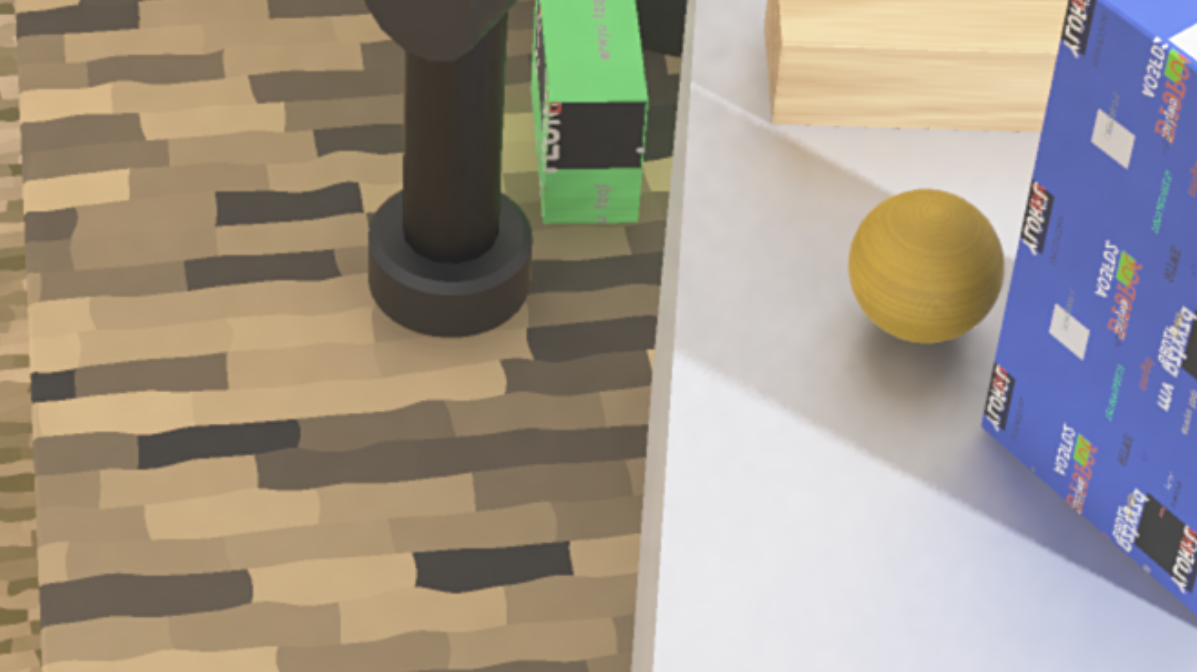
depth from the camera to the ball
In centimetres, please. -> 81.9
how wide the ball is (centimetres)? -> 4.2
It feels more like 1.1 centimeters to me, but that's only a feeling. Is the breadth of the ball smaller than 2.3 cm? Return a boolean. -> False
